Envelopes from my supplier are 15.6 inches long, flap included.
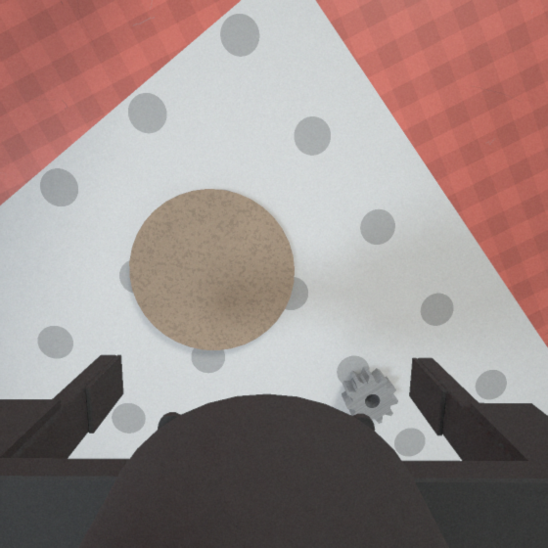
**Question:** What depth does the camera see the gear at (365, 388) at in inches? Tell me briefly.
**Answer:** Estimated at 8.4 inches.

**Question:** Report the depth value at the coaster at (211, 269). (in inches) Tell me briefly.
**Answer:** Estimated at 8.2 inches.

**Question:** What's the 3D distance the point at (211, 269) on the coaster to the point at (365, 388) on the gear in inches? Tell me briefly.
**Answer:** I'd say 4.2 inches.

